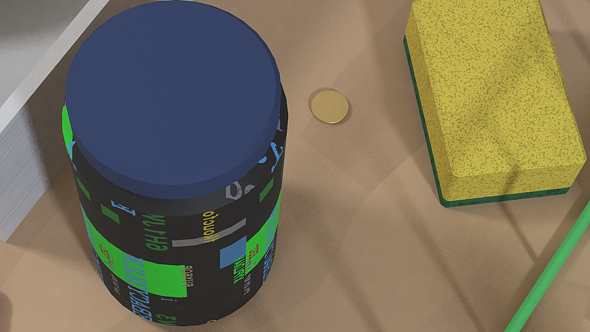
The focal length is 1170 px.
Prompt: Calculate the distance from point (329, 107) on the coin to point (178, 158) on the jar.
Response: It's about 18 cm.

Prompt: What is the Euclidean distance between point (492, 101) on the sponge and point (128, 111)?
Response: Estimated: 20 cm.

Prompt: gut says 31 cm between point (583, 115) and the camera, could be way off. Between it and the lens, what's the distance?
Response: Its depth is about 57 cm.

